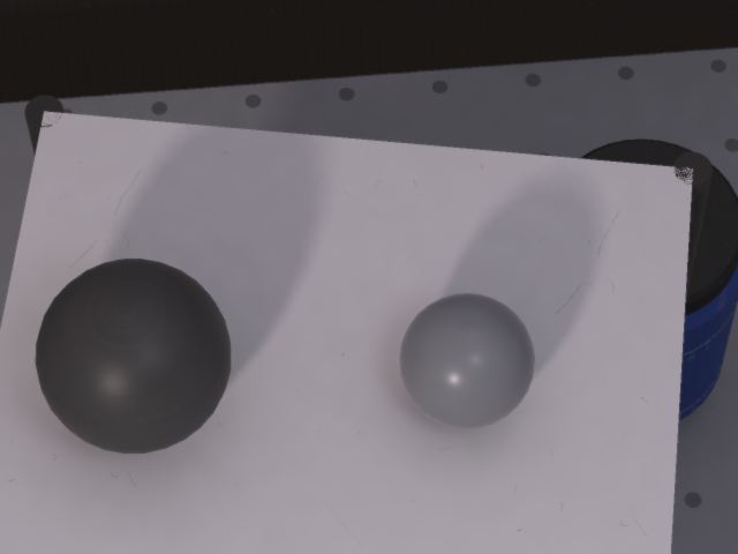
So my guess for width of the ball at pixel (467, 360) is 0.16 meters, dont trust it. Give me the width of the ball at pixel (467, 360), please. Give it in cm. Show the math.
Depth ≈ 75.2 cm
Edges: (399, 361), (534, 361)
Size in pixels = 534 - 399 = 135 px
Focal length ≈ 2590 px
Physical size = depth * size in pixels / focal length = 75.2 * 135 / 2590 = 3.9 cm
